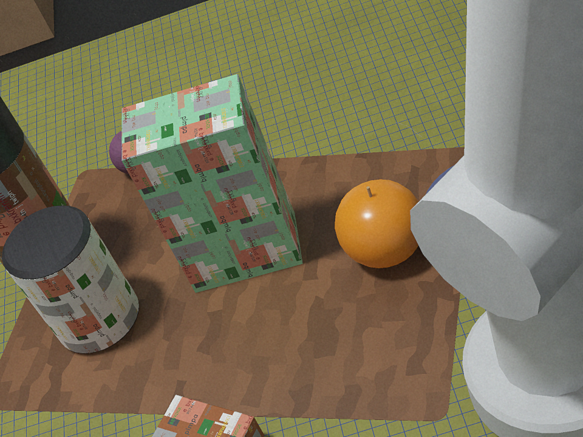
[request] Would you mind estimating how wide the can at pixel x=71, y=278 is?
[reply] Something like 72mm.
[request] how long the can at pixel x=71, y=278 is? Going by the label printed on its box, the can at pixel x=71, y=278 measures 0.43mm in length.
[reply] That 0.43mm doesn't fit this picture. I'd estimate 126mm.
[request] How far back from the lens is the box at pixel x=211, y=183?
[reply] It's 786mm away.
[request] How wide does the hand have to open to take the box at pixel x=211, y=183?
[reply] 108mm
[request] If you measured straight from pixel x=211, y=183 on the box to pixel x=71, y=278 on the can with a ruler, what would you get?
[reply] It's about 130mm.
